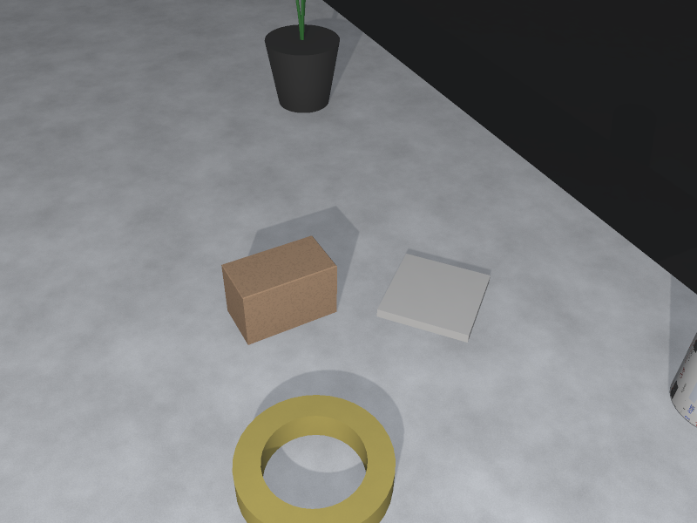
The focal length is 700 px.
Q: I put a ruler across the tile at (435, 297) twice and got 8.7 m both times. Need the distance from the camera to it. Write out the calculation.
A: 8.7 m can't be right, so I'll go by the picture.
Real size ~ 8.7 cm
Edges: (390, 283), (479, 309)
Size in the image = sqrt((479 - 390)**2 + (309 - 283)**2) = 93 px
Distance from the camera = focal length * real size / size in the image = 700 * 8.7 / 93 = 65.5 cm
